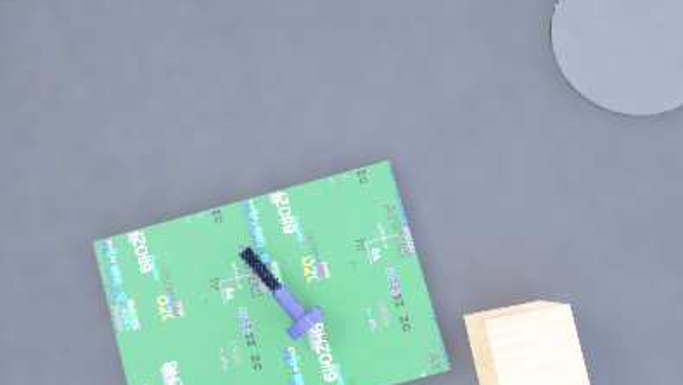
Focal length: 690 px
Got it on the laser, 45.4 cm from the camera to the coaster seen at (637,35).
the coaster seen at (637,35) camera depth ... 45.4 cm
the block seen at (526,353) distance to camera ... 38.6 cm
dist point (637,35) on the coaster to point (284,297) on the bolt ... 26.6 cm
